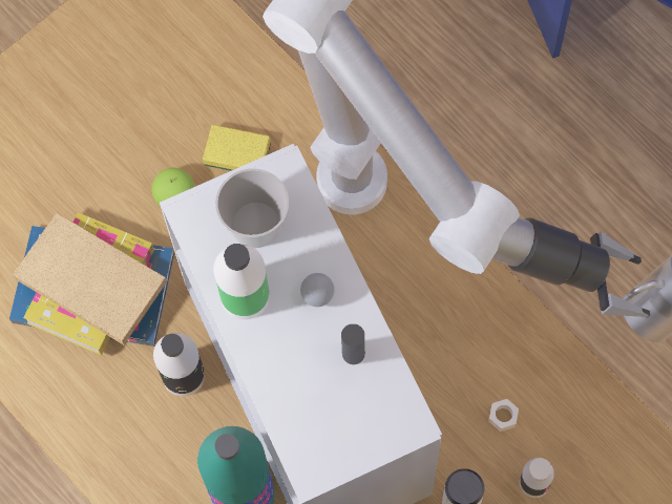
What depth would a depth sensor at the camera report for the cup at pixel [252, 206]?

8 feet.

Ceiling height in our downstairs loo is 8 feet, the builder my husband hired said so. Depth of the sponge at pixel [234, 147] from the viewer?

9 feet.

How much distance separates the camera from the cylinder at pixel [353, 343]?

7 feet.

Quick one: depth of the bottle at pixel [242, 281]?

7 feet.

